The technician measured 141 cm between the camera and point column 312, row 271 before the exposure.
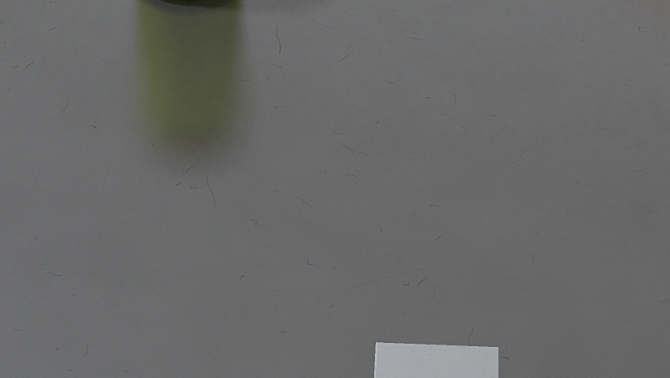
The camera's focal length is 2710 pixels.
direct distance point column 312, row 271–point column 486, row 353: 17 cm.
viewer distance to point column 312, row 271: 141 cm.
